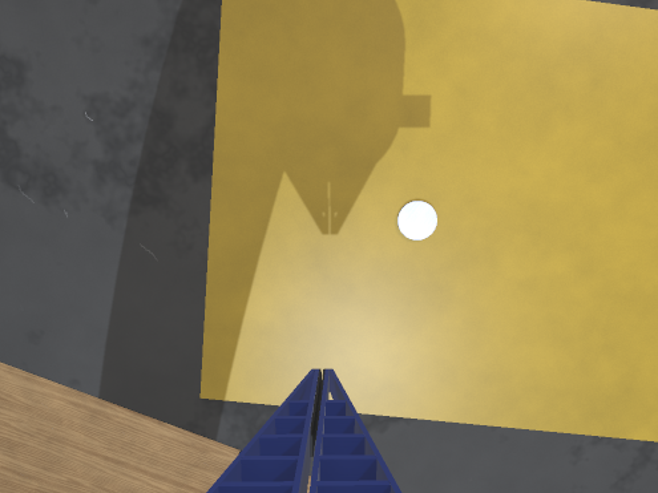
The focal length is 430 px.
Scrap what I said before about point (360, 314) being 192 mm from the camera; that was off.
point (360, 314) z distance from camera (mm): 265
